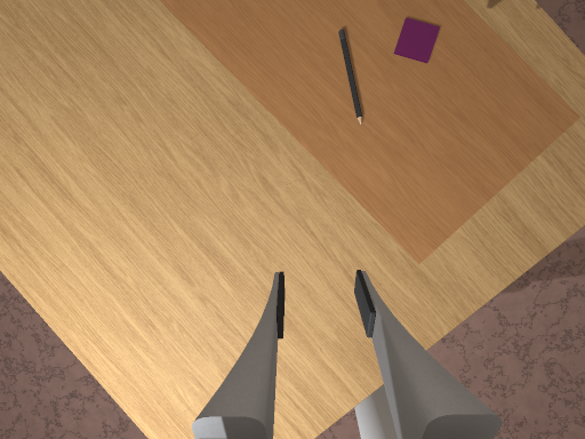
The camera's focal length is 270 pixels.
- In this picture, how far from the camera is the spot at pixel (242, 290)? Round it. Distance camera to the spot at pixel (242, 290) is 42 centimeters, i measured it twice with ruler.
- The camera is 42 centimeters from the spot at pixel (242, 290).
